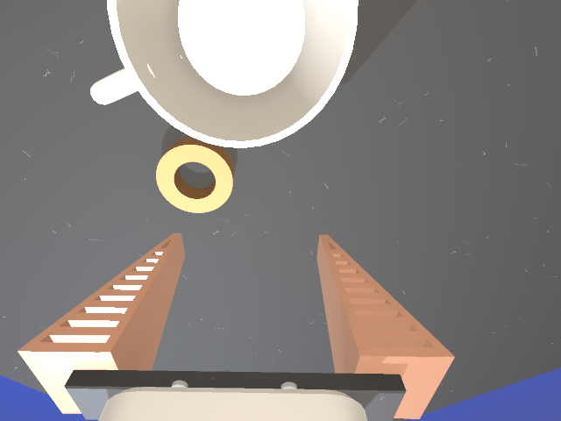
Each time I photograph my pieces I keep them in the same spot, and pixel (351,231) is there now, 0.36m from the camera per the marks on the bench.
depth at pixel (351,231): 0.36m
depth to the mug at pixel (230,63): 0.25m
